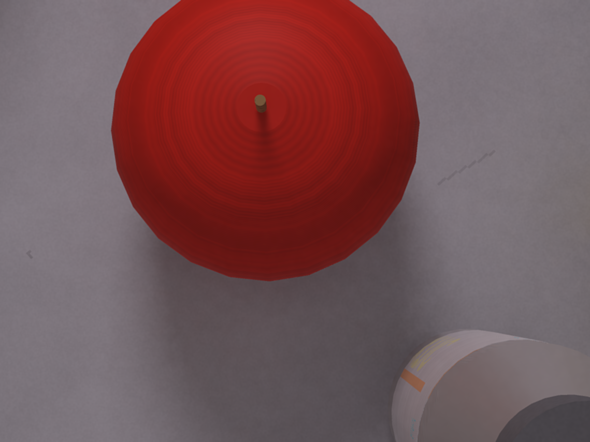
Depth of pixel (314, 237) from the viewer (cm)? 29.1 cm
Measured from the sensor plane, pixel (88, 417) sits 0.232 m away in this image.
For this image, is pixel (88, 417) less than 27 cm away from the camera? yes
